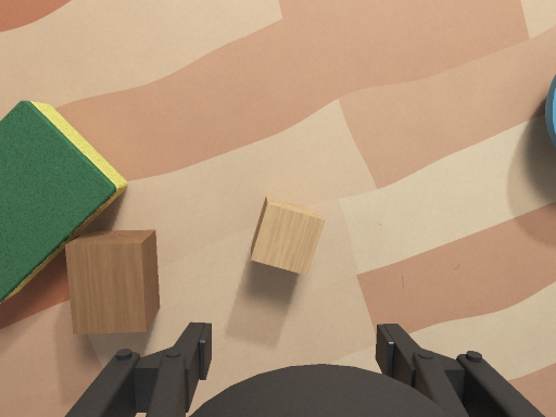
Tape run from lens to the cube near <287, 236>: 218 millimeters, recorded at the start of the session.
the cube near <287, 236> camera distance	218 millimeters.
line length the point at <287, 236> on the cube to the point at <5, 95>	172 millimeters.
